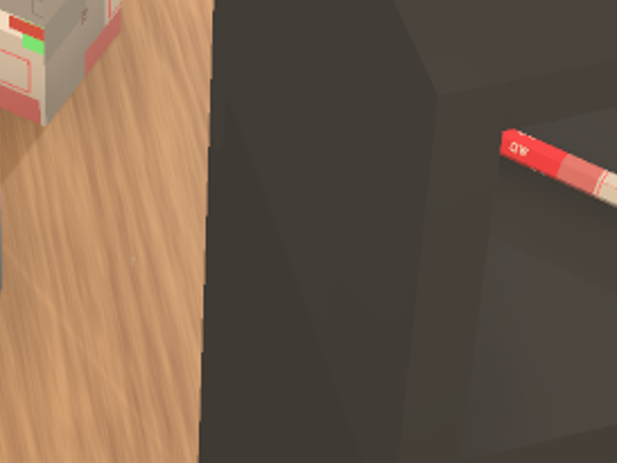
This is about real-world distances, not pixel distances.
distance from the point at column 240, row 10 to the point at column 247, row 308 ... 11 cm
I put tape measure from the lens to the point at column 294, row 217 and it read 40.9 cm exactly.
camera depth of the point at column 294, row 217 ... 40.9 cm
